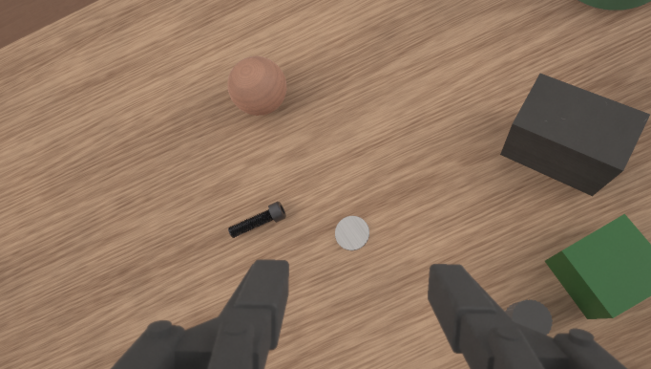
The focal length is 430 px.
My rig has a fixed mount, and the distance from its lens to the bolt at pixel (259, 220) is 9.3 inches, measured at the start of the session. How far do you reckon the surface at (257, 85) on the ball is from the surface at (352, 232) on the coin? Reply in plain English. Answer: The 3D distance between the surface at (257, 85) on the ball and the surface at (352, 232) on the coin comes to 3.7 inches.
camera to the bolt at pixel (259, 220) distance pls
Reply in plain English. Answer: The camera is separated from the bolt at pixel (259, 220) by 9.3 inches.
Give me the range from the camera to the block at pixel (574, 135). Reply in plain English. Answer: Measured from the camera, the block at pixel (574, 135) is 7.1 inches away.
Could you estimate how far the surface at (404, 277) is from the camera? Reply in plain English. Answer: The depth of the surface at (404, 277) is 8.5 inches.
